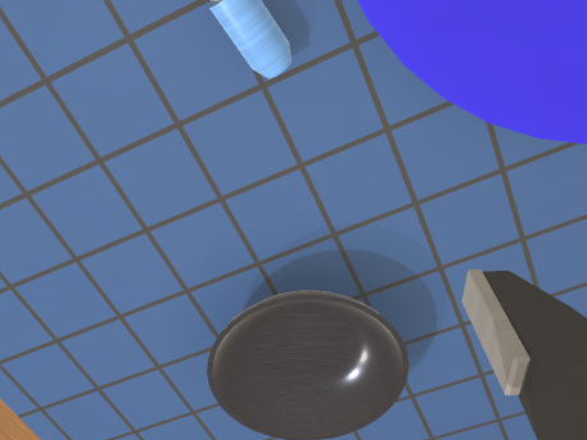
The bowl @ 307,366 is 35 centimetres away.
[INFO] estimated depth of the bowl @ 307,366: 35 centimetres.
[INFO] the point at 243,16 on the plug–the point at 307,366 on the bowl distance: 20 centimetres.
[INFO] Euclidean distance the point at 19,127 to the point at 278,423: 21 centimetres.
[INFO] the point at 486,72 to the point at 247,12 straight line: 10 centimetres.
